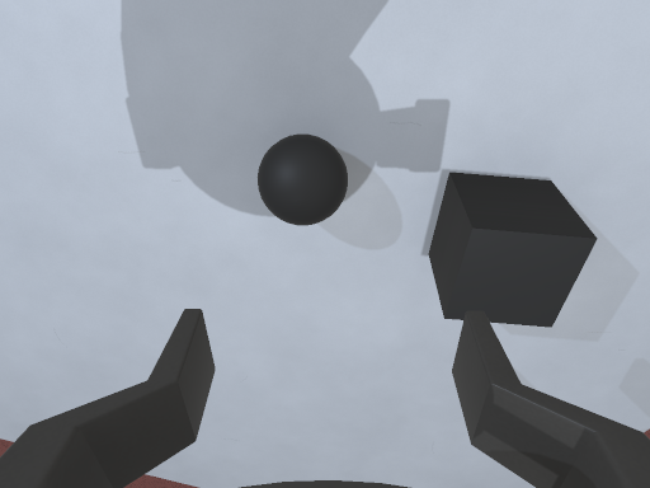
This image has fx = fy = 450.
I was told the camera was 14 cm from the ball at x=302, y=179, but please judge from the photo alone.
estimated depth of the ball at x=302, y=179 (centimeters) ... 18
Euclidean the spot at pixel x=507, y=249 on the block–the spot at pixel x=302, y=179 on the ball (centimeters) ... 9
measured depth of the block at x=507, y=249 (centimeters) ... 18
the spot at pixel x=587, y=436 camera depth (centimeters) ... 8
